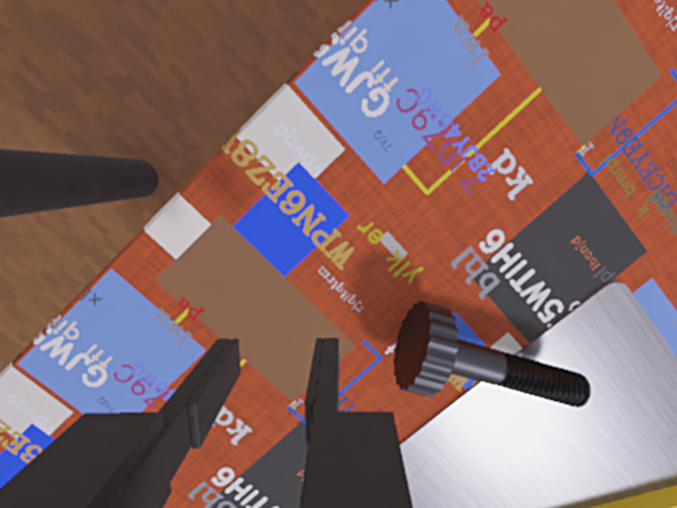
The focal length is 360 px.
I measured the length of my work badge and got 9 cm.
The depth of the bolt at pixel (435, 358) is 13.8 cm.
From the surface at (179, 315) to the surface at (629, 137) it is 21.9 cm.
